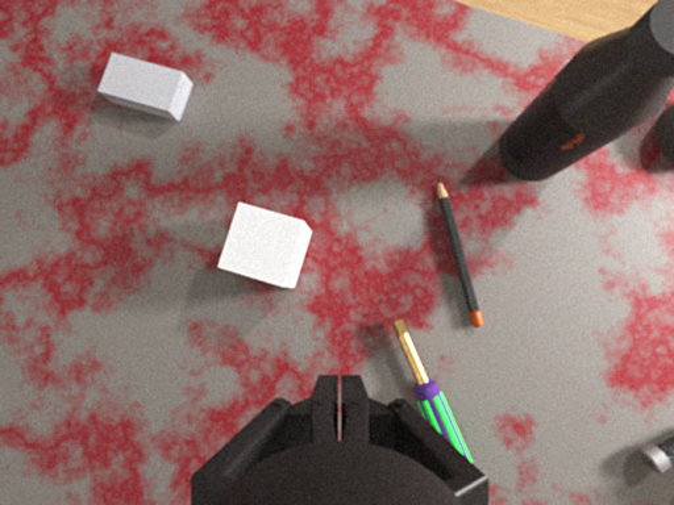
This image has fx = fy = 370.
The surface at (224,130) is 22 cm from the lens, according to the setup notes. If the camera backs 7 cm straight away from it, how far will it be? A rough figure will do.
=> 29 cm
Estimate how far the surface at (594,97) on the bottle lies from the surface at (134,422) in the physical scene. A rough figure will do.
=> 26 cm
